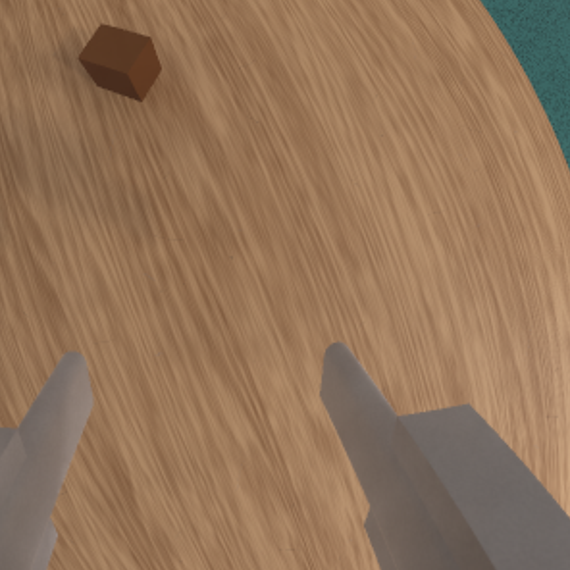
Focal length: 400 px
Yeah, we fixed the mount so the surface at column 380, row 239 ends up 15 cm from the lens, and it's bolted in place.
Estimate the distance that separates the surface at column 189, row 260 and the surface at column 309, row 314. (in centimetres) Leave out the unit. 4.8
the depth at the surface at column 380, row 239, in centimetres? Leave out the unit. 15
